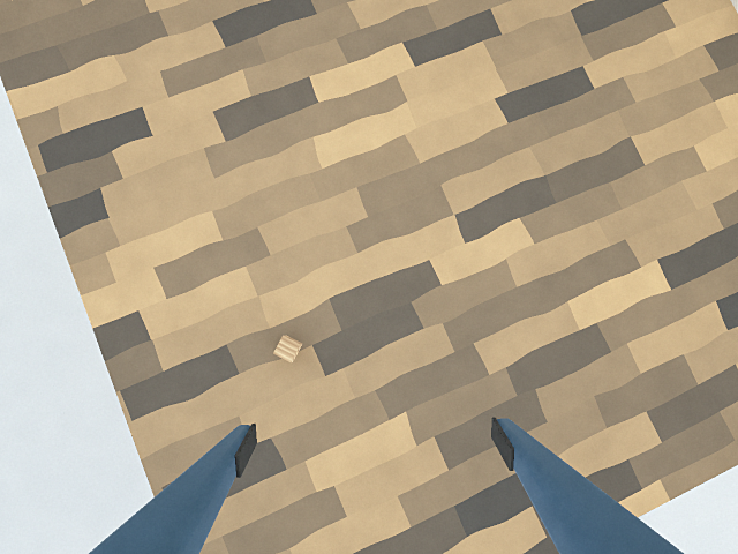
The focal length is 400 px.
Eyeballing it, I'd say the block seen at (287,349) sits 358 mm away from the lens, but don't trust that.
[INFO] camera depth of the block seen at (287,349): 413 mm.
